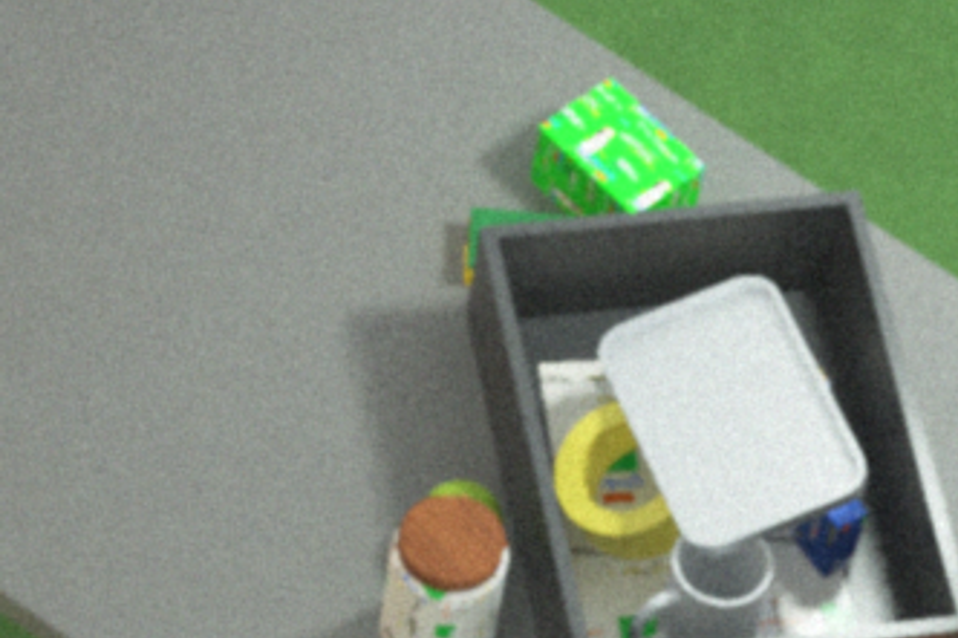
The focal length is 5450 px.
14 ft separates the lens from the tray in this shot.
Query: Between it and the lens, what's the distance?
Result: 14 ft.
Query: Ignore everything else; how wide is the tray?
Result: 0.5 ft.
